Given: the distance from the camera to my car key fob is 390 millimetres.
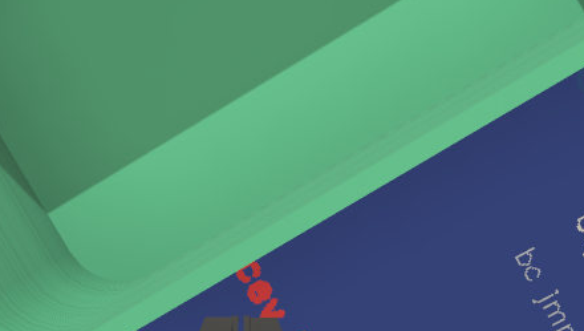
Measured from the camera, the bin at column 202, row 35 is 254 millimetres away.
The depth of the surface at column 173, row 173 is 256 millimetres.
